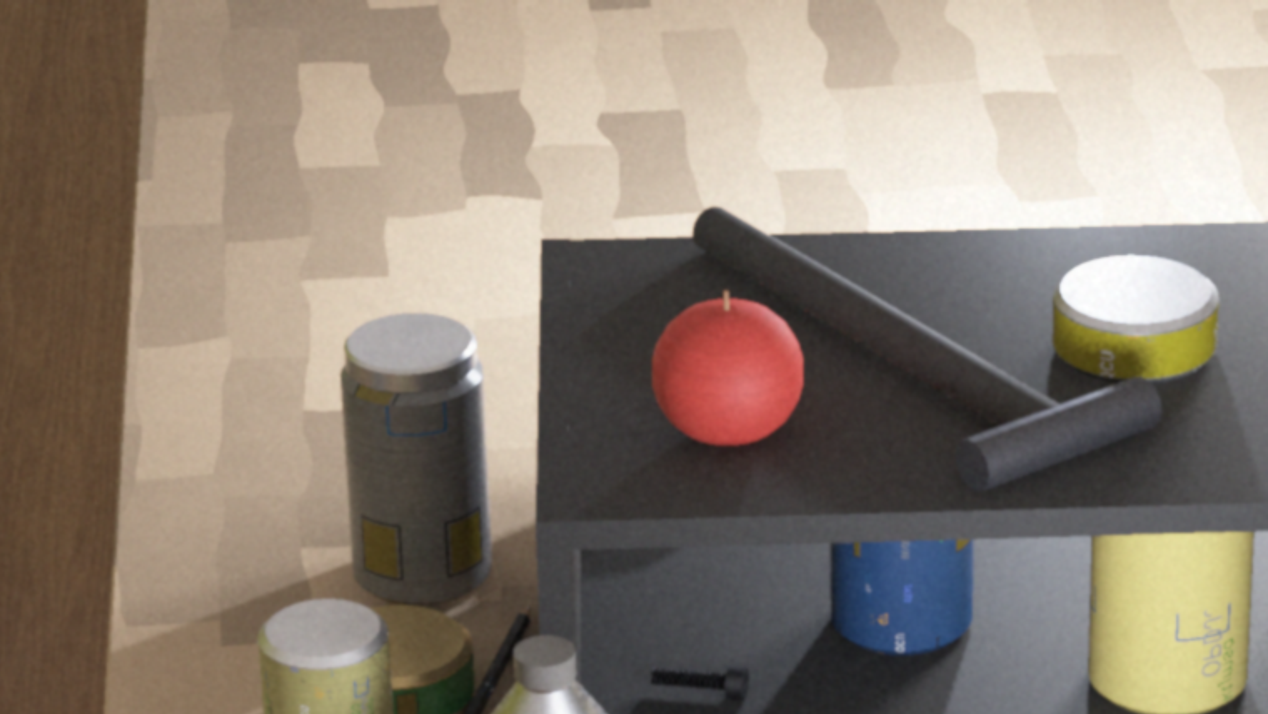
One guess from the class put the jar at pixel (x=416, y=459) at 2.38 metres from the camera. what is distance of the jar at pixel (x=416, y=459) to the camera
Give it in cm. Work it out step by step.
Real span ≈ 16.3 cm
Opposite edges: (408, 312), (423, 604)
Span in pixels = √((423 − 408)² + (604 − 312)²) = 292 px
Focal length ≈ 4700 px
Depth = focal length × real span / span in pixels = 4700 × 16.3 / 292 = 262.4 cm
